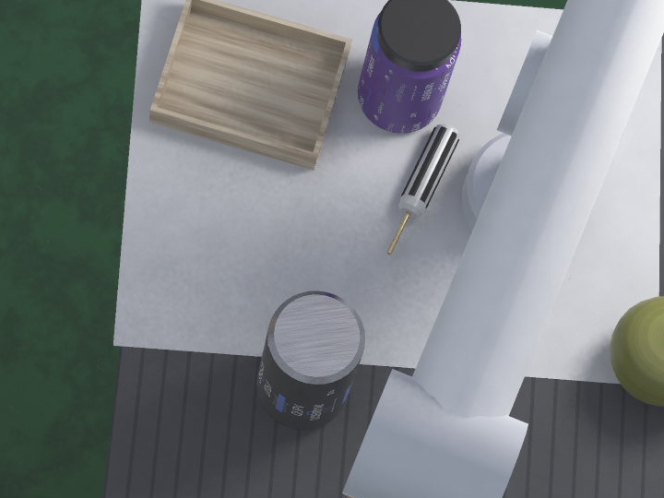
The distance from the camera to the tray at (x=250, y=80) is 6.4 ft.
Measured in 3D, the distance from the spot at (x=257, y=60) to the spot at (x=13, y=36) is 3.2 ft.
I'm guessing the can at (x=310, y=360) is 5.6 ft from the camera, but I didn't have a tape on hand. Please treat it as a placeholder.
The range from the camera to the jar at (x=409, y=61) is 6 ft.
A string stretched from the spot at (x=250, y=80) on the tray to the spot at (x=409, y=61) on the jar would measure 0.5 ft.
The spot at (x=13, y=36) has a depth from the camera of 9.5 ft.
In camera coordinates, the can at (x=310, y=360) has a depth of 5.8 ft.
